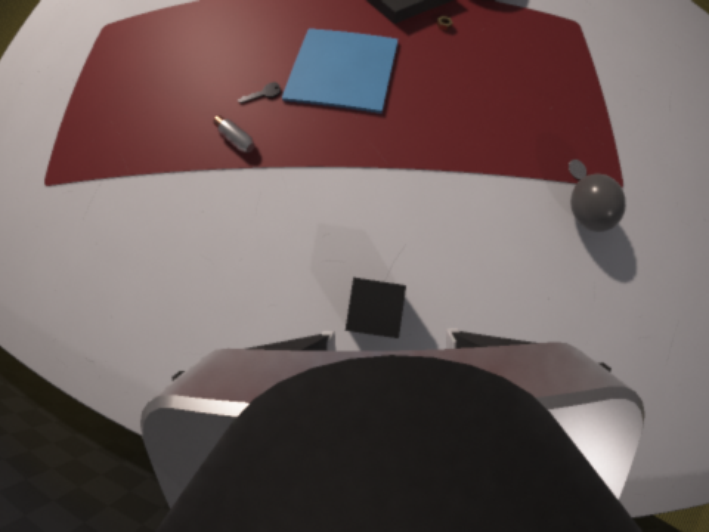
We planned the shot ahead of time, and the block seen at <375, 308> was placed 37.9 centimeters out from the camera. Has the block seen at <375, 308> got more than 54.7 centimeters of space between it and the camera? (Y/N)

N

